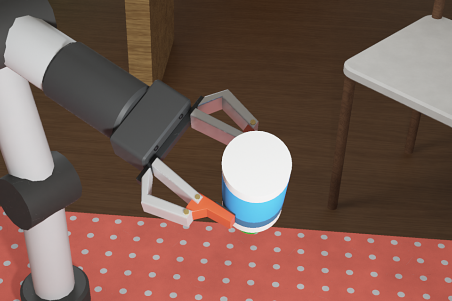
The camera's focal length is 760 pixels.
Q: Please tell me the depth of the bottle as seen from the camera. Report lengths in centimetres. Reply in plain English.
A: 54.2 cm from the camera.
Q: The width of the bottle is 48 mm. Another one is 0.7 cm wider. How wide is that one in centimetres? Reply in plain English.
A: That comes to 5.5 cm.
